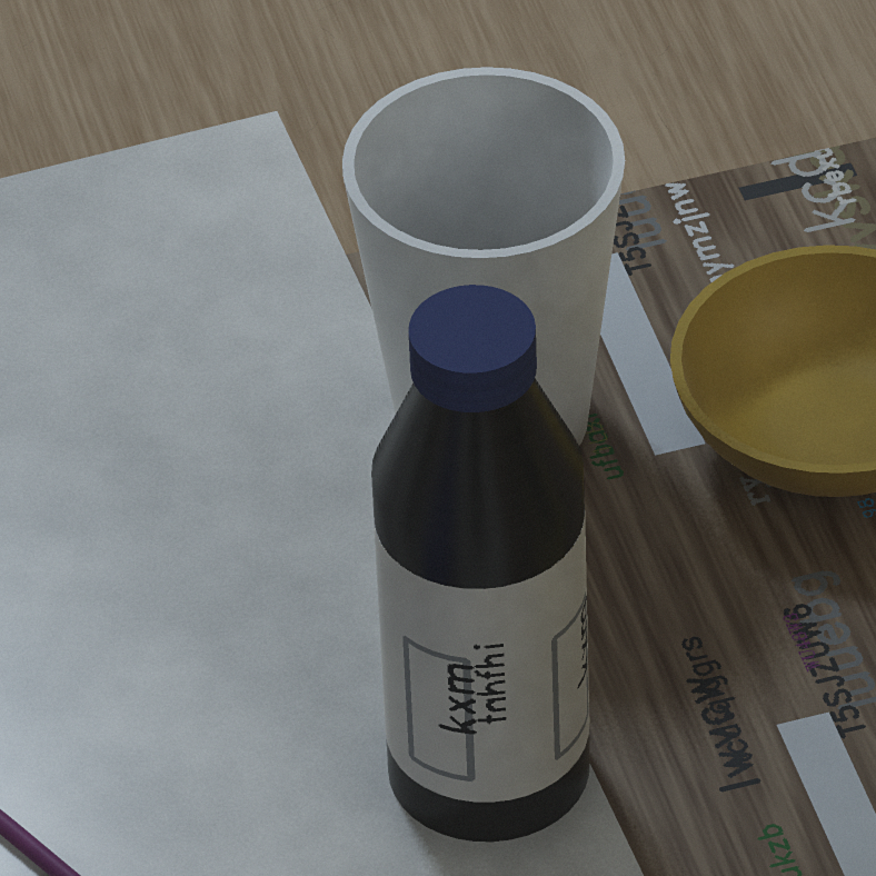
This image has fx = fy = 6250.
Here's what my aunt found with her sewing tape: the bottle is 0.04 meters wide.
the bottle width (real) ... 0.04 meters.
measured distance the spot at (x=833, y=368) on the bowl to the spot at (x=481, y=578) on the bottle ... 0.17 meters.
